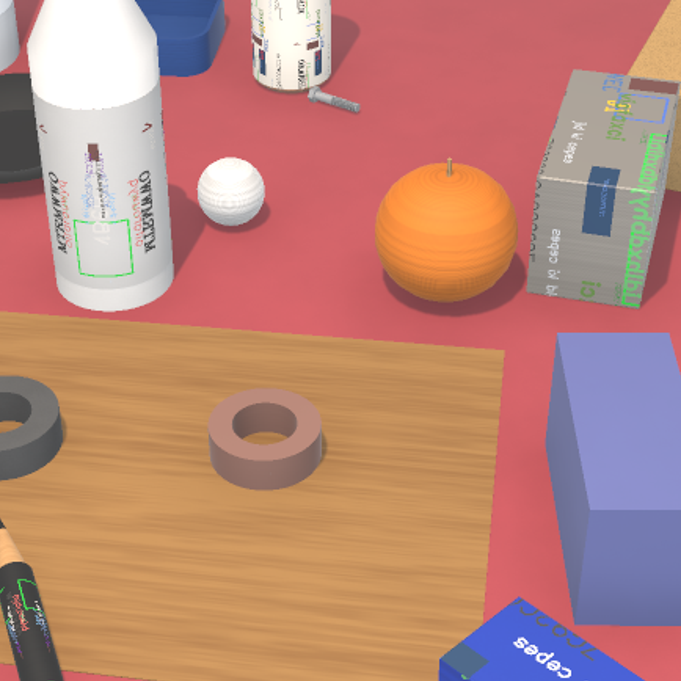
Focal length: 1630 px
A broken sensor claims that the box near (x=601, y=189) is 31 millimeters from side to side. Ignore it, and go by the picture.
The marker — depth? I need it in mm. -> 685 millimeters
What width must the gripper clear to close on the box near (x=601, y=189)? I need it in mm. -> 65 millimeters
